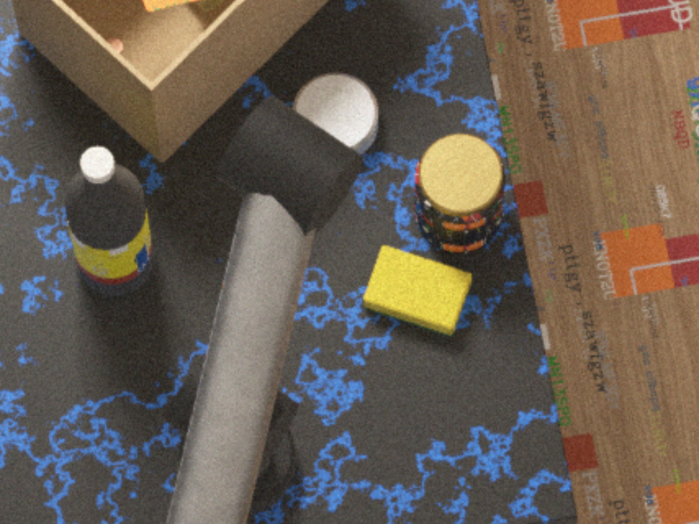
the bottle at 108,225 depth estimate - 4.56 m
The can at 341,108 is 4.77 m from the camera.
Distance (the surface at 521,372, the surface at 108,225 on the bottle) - 0.45 m
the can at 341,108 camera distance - 4.77 m
